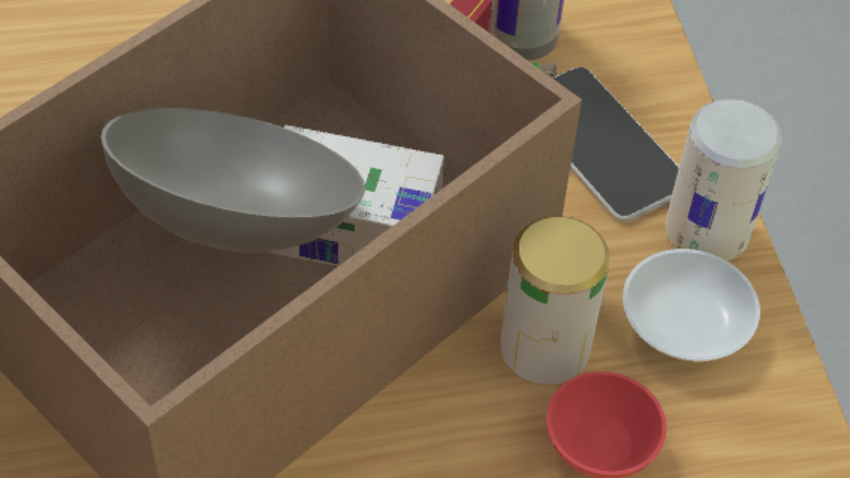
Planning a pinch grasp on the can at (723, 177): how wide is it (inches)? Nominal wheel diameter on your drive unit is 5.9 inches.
Roughly 2.4 inches
